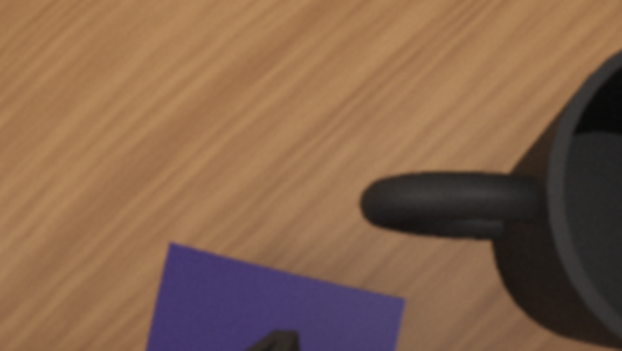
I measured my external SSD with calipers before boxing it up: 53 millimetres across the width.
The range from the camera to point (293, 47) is 212 millimetres.
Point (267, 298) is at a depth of 144 millimetres.
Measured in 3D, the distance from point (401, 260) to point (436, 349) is 28 millimetres.
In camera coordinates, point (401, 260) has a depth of 195 millimetres.
